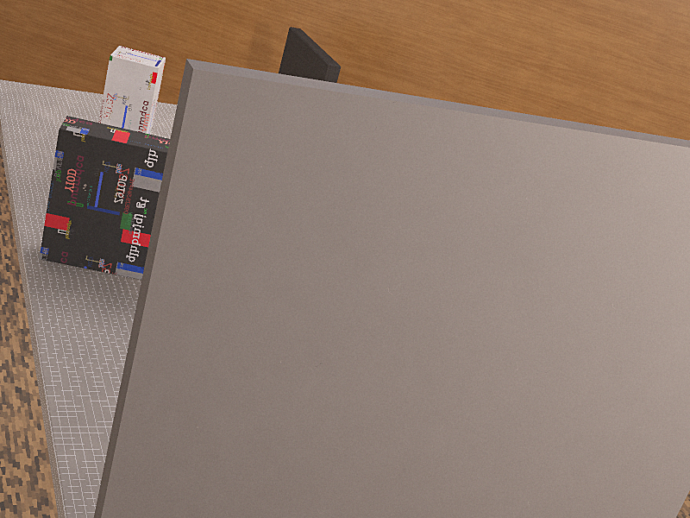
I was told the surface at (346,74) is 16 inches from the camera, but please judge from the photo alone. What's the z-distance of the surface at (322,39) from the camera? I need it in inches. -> 152
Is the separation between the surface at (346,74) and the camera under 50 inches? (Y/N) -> N
